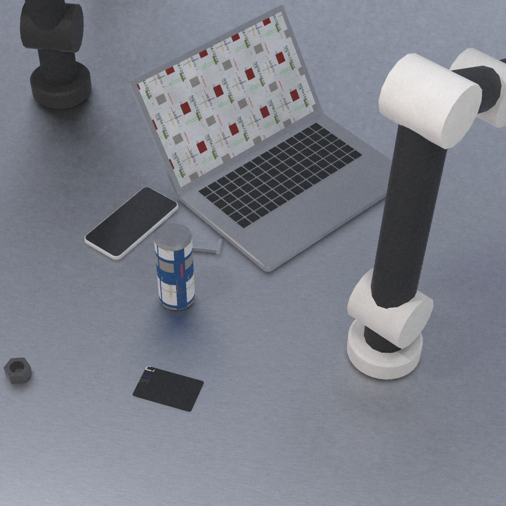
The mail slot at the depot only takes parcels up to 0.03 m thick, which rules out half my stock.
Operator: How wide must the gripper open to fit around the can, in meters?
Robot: Something like 0.05 m.
